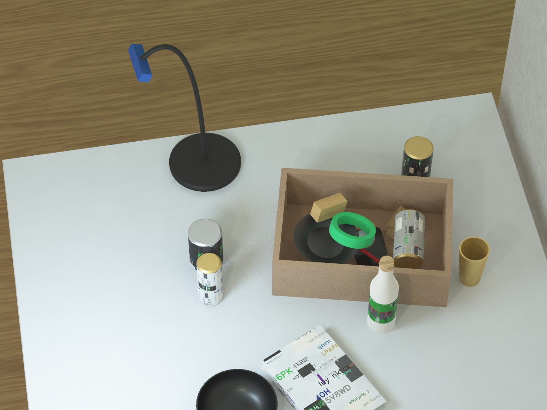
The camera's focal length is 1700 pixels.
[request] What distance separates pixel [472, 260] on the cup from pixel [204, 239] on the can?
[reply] 0.58 metres.
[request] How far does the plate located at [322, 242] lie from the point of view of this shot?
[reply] 3.71 metres.
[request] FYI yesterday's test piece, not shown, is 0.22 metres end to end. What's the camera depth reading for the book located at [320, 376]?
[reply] 3.56 metres.
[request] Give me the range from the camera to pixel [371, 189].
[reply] 3.78 metres.
